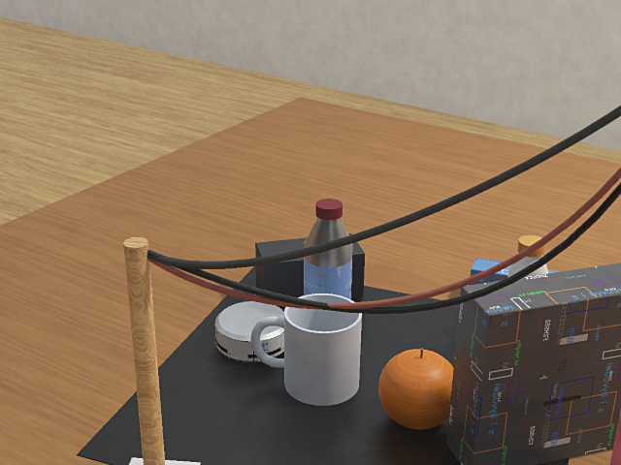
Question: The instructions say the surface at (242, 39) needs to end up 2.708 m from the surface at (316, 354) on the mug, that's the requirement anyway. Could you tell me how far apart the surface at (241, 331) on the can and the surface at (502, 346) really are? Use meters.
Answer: 0.328 m

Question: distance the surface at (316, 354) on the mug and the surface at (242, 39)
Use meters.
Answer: 3.663 m

